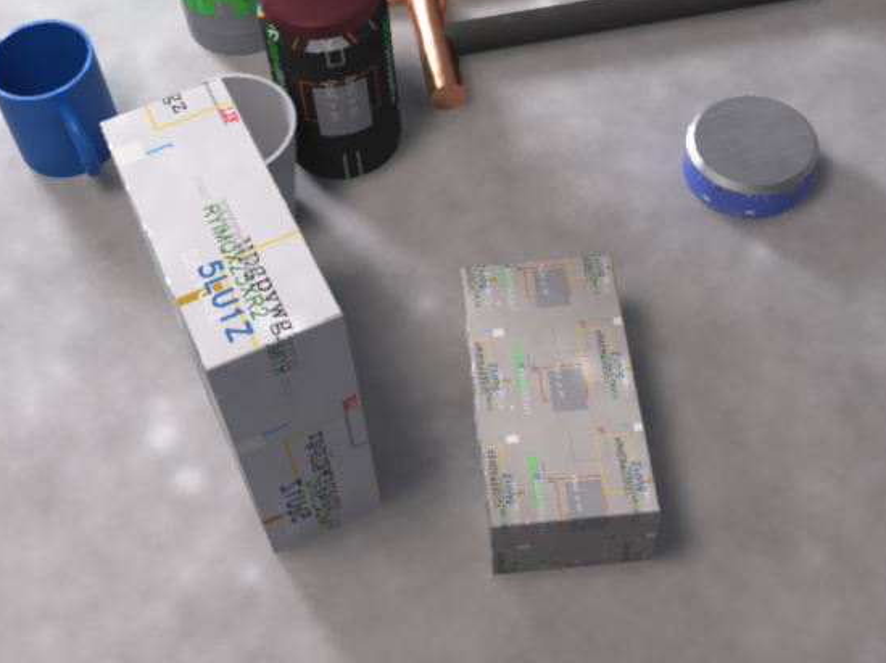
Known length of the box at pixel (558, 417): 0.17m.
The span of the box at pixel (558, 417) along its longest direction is 0.17m.
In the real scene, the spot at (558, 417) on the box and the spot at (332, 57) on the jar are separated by 0.25m, point to point.
